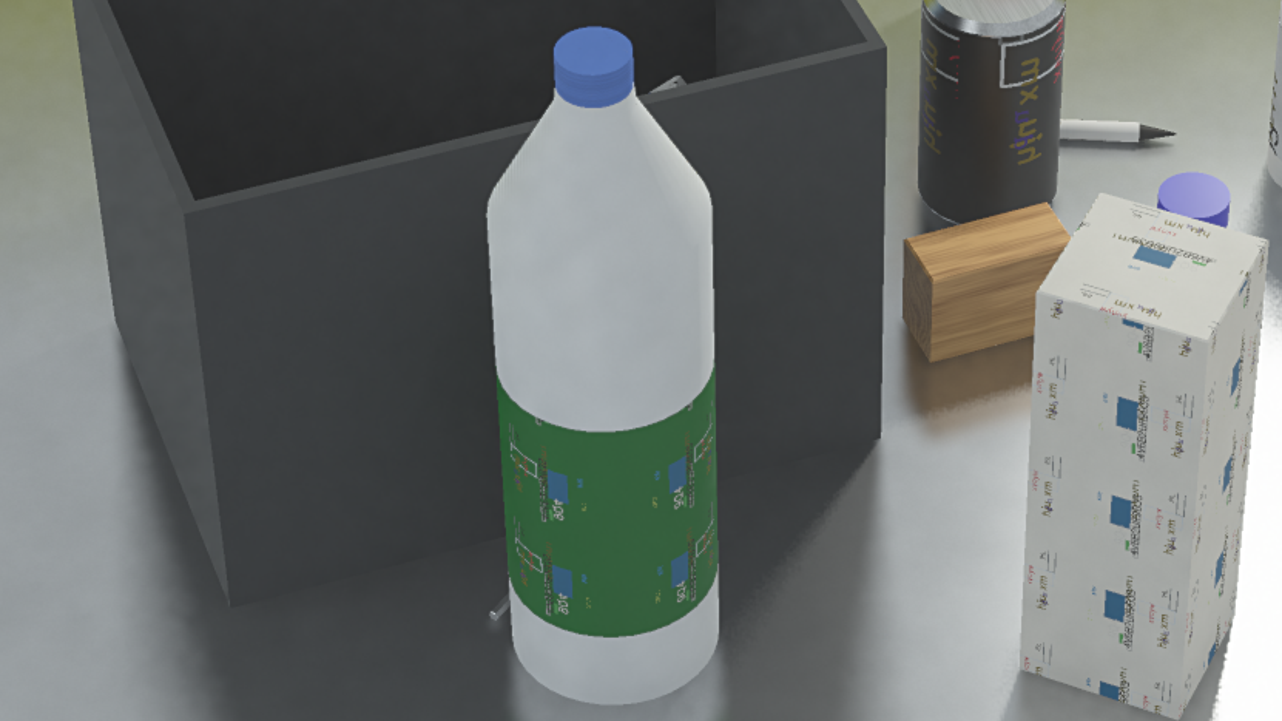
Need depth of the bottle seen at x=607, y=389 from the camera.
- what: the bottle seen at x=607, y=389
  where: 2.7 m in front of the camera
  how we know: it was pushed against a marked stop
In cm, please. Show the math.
Distance ≈ 270.0 cm (given)
There's nothing to calculate: the depth is 270.0 cm.
